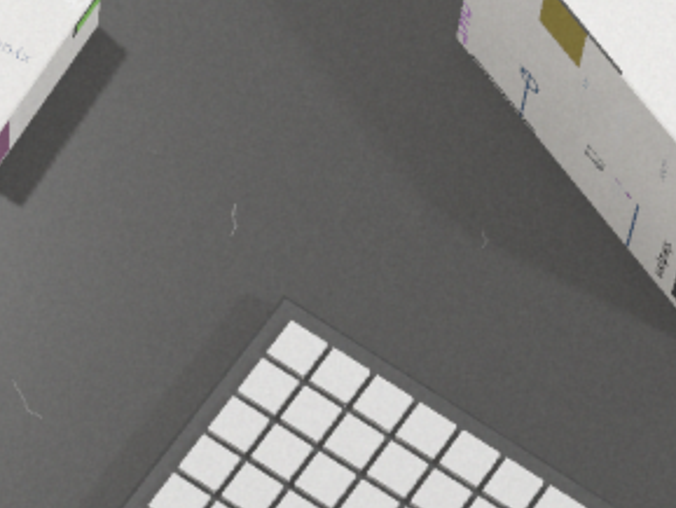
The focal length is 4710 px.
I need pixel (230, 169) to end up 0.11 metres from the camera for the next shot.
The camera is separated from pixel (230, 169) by 1.78 metres.
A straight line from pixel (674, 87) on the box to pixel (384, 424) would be 0.16 metres long.
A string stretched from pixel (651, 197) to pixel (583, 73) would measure 0.05 metres.
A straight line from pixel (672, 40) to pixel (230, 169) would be 0.18 metres long.
